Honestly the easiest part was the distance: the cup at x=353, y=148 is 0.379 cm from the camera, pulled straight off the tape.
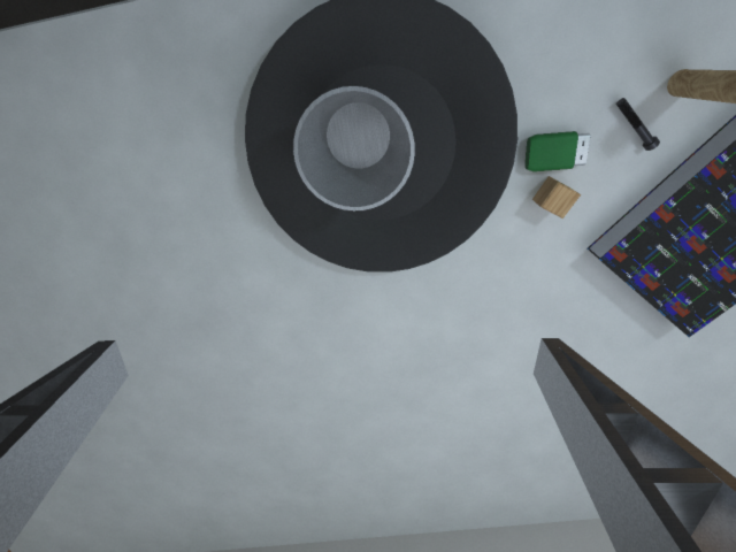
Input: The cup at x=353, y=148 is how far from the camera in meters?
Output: That 0.379 cm doesn't fit this picture. I'd estimate 0.379 metres.
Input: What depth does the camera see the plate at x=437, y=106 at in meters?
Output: 0.365 metres
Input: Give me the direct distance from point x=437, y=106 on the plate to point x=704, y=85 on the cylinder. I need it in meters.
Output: 0.2 metres
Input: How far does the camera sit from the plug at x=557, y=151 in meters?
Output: 0.372 metres
